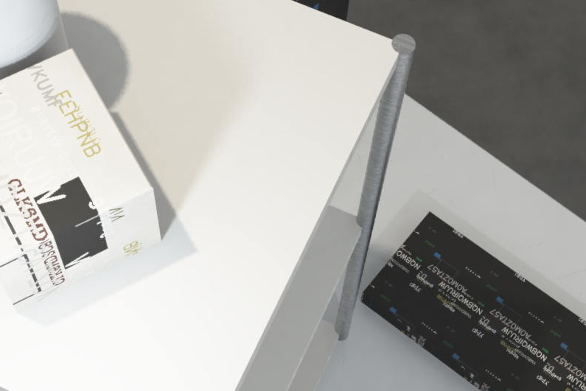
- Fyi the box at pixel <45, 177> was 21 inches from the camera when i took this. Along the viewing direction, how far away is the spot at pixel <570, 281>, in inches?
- 42.7 inches
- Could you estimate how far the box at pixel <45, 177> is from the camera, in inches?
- 21 inches
